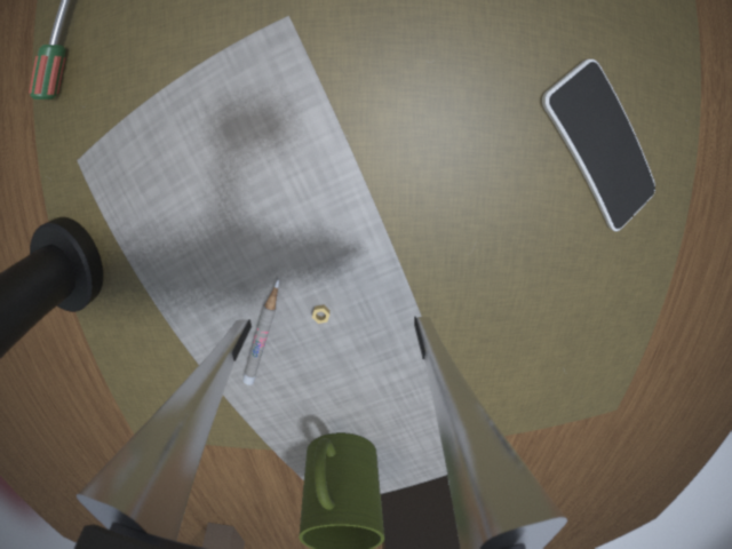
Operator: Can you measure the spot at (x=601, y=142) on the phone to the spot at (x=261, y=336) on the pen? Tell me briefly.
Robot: Approximately 0.321m.
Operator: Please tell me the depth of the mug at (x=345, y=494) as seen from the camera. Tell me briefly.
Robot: Estimated at 0.268m.
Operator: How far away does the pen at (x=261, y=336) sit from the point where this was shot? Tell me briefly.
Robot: Looks like 0.272m.
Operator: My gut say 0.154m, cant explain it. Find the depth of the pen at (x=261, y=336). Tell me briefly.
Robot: 0.272m, roughly.
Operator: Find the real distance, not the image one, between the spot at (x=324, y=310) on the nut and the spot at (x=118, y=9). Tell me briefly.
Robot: Around 0.305m, point to point.
